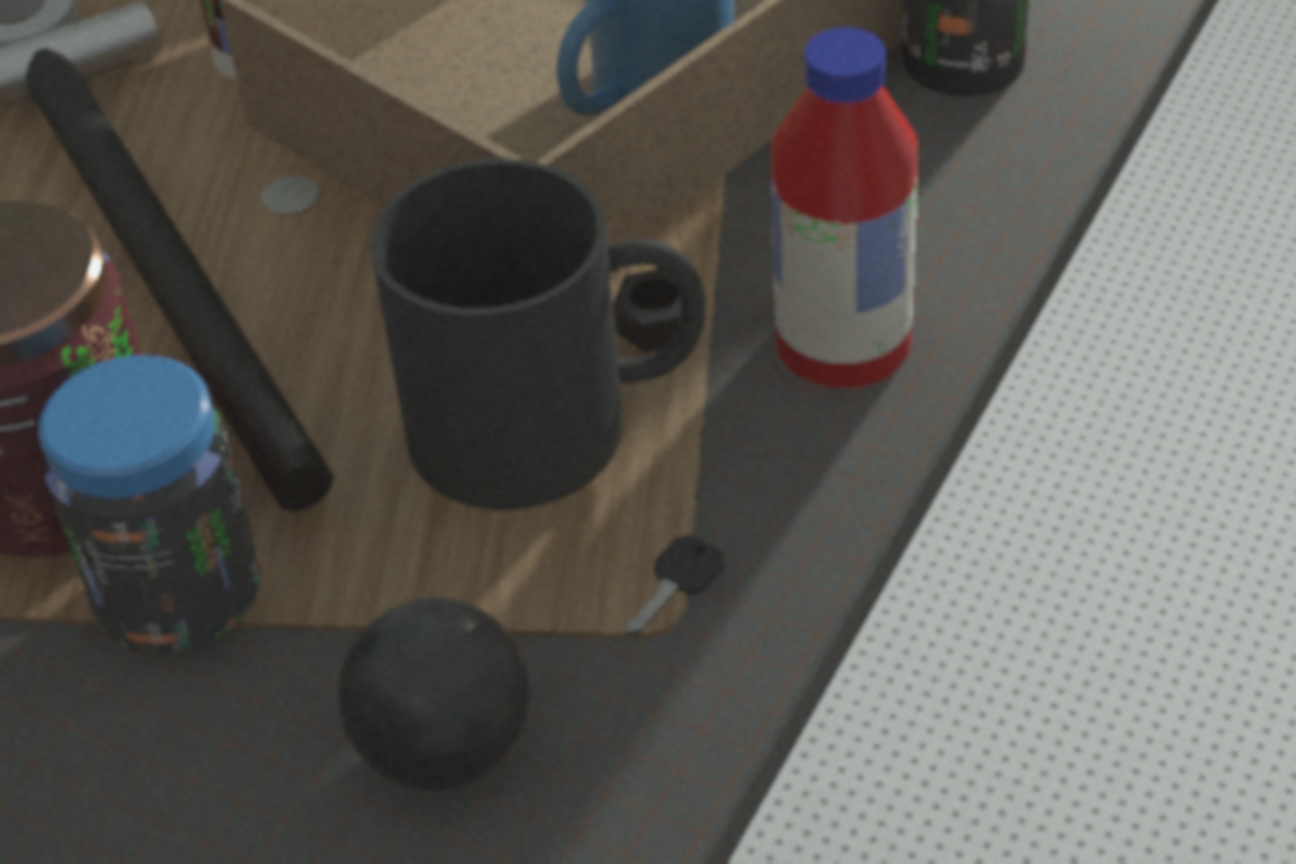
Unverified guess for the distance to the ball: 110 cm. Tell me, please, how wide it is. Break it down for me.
Distance from the camera ≈ 77.6 cm
Endpoints: (365, 762), (502, 625)
Apparent size = √((502 - 365)² + (762 - 625)²) = 194 px
Focal length ≈ 2270 px
Real size = distance from the camera · apparent size / focal length = 77.6 · 194 / 2270 = 6.6 cm
